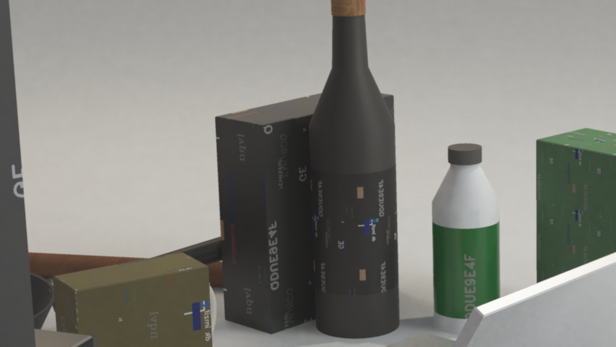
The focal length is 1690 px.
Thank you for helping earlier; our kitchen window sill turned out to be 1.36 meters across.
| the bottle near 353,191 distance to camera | 1.46 meters |
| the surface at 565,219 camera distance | 1.48 meters |
